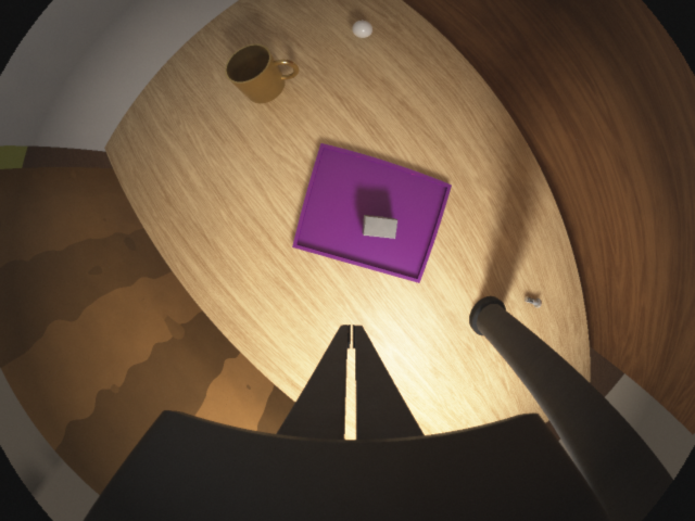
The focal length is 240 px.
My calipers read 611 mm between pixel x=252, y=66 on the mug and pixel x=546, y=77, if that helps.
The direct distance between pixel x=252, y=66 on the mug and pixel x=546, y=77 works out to 611 mm.
